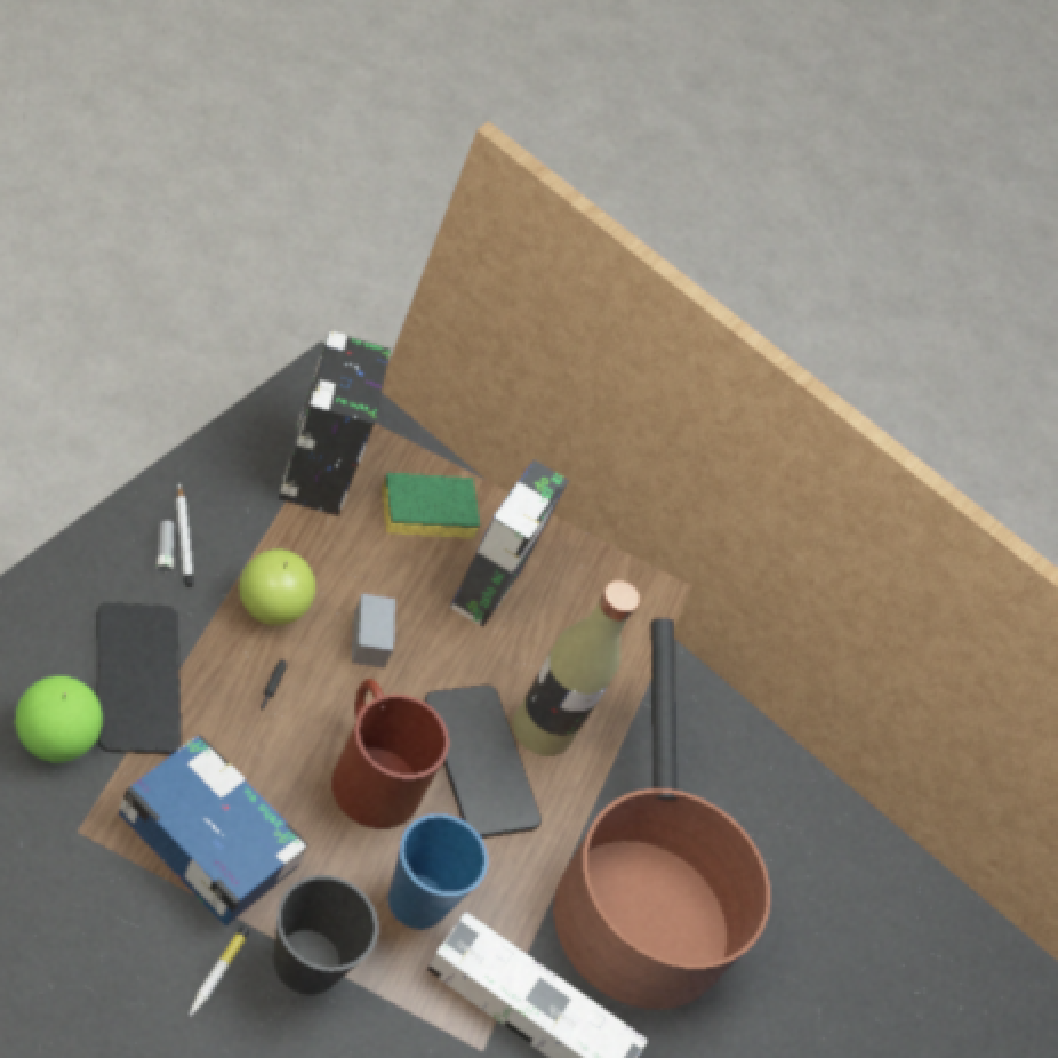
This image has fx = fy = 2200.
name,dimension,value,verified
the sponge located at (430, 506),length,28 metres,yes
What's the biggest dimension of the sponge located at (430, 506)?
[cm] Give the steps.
28 metres can't be right, so I'll go by the picture.
Depth ≈ 216.9 cm
Edge pixels: (383, 502), (477, 508)
Apparent span = √((477 - 383)² + (508 - 502)²) = 94 px
True span = depth × apparent span / focal length = 216.9 × 94 / 2200 = 9.3 cm
